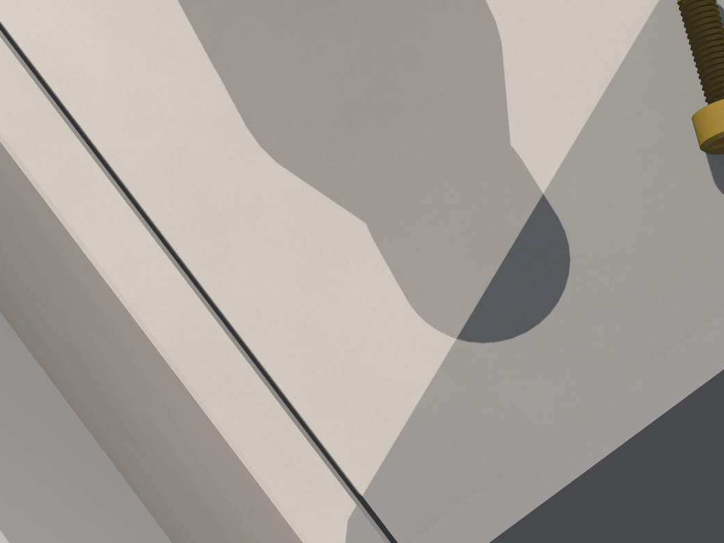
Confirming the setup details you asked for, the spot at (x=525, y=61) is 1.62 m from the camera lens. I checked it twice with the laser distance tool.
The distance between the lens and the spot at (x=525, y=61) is 1.62 m.
